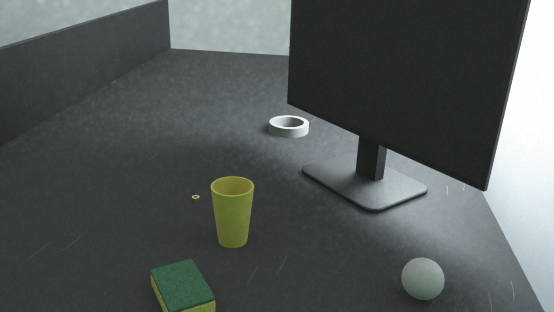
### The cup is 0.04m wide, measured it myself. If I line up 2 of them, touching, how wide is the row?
0.08m.

